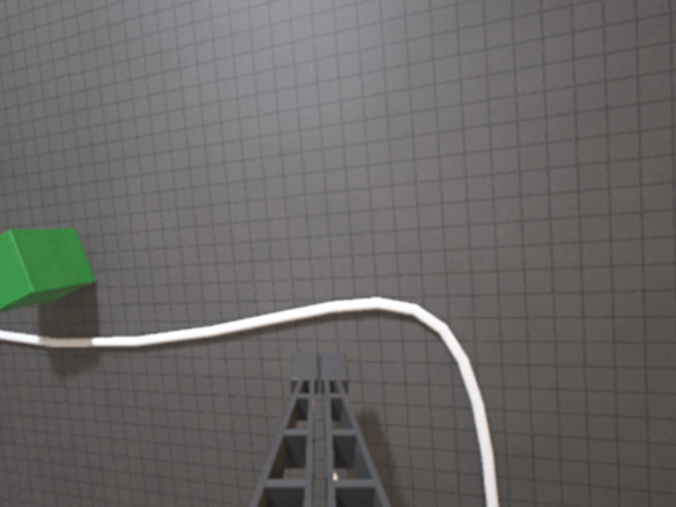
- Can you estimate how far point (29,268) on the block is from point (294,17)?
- approximately 17.6 cm
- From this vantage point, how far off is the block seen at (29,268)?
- approximately 14.2 cm
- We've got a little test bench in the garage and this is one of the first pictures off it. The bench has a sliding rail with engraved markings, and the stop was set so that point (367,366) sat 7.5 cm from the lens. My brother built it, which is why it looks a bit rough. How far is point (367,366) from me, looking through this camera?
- 7.5 cm
